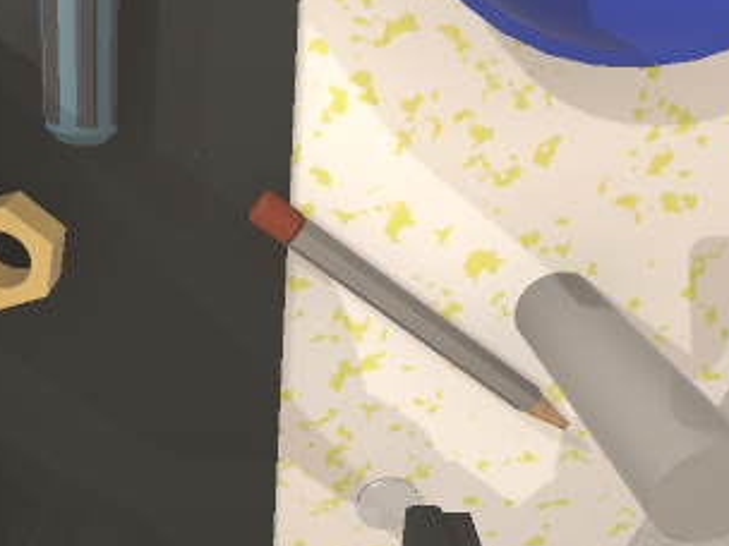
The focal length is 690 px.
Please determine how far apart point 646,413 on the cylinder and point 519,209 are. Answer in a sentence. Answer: Measured point to point, point 646,413 on the cylinder and point 519,209 are 71 millimeters apart.
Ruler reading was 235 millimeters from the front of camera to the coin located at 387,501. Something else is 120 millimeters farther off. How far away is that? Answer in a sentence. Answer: Going by the figure you gave, it's 355 millimeters.
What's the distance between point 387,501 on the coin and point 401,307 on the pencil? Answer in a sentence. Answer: As the crow flies, point 387,501 on the coin to point 401,307 on the pencil is 79 millimeters.
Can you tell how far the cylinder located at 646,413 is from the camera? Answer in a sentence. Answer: Seen from the camera, the cylinder located at 646,413 lies at a depth of 150 millimeters.
